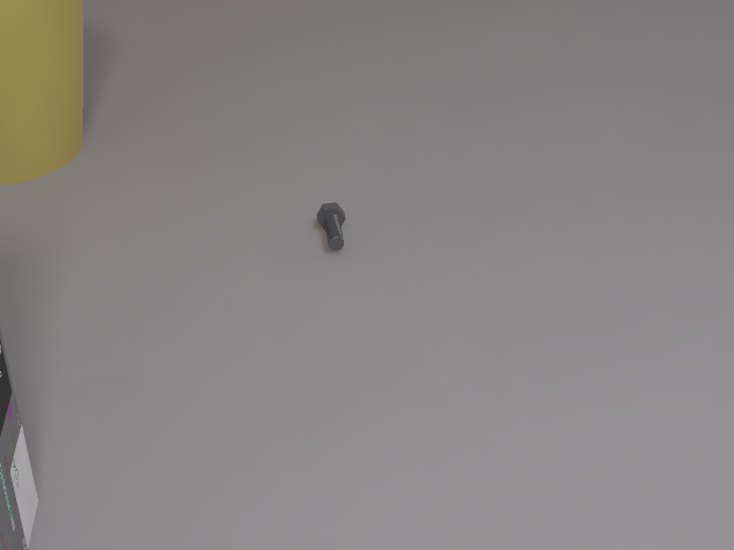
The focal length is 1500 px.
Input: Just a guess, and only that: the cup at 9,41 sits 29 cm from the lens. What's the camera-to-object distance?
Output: 57.8 cm
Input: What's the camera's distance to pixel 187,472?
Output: 45.8 cm
